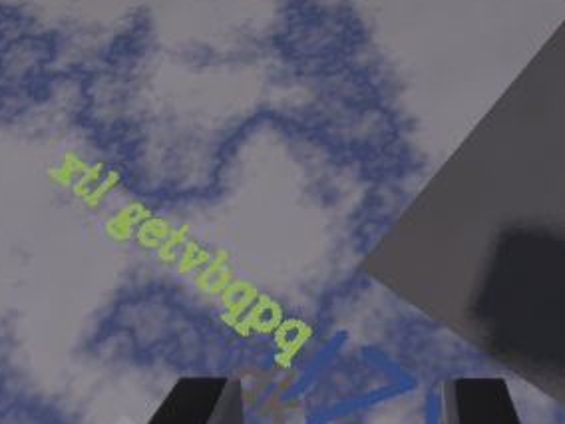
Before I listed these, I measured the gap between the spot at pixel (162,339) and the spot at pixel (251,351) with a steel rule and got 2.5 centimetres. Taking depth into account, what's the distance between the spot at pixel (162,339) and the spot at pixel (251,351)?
2.5 centimetres.
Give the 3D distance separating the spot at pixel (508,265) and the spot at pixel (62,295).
12.3 centimetres.
